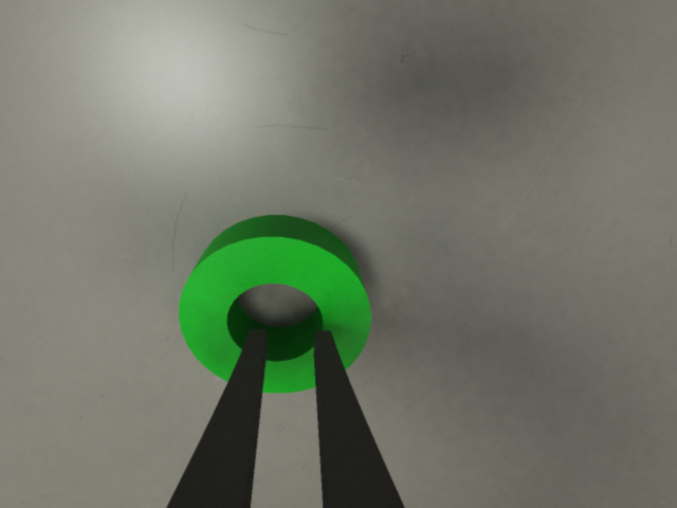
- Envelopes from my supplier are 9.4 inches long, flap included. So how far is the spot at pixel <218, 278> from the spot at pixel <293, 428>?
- A string stretched from the spot at pixel <218, 278> to the spot at pixel <293, 428> would measure 3.9 inches.
